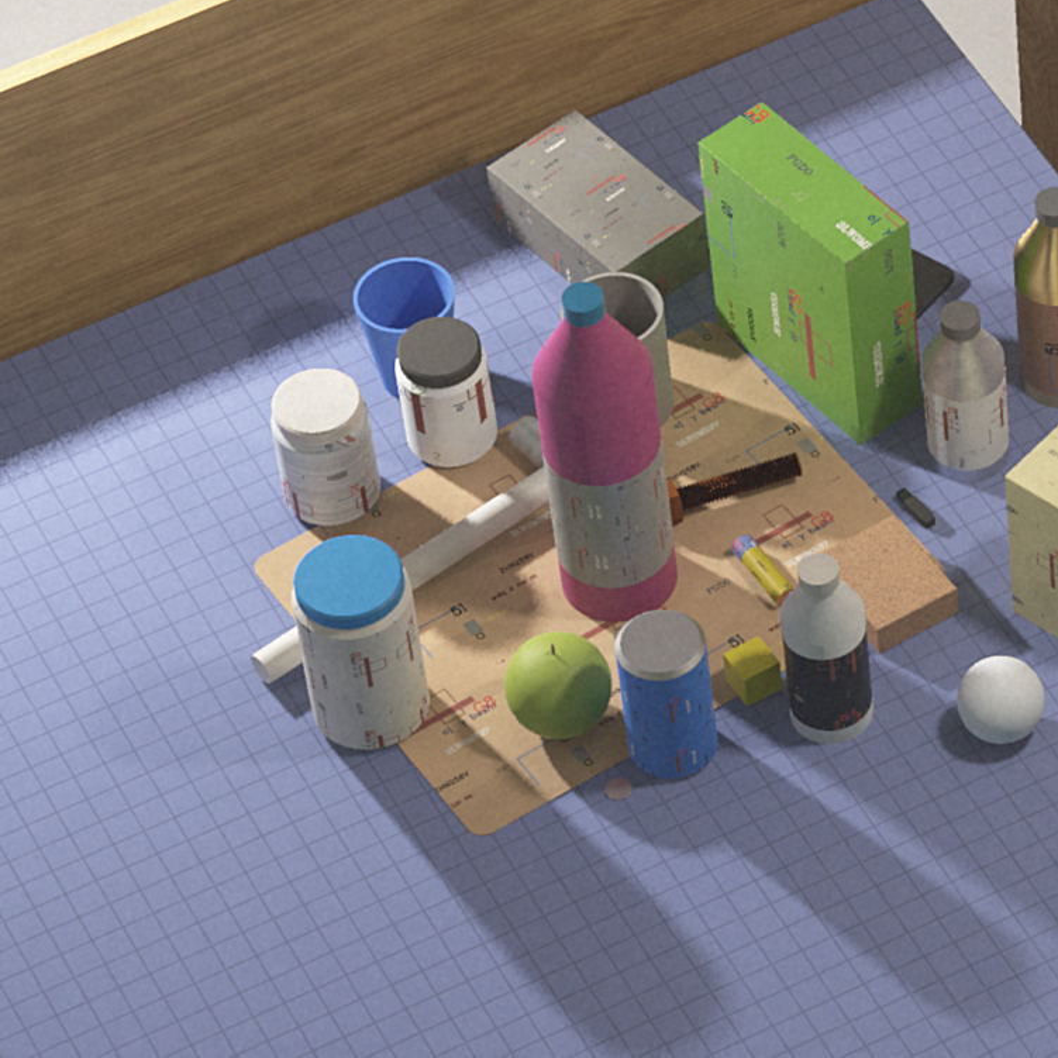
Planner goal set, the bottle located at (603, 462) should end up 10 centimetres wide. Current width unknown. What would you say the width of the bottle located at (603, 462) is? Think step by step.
Depth ≈ 468.6 cm
Opposite edges: (545, 459), (661, 444)
Apparent size = √((661 − 545)² + (459 − 444)²) = 117 px
Focal length ≈ 6430 px
Real size = depth × apparent size / focal length = 468.6 × 117 / 6430 = 8.5 cm
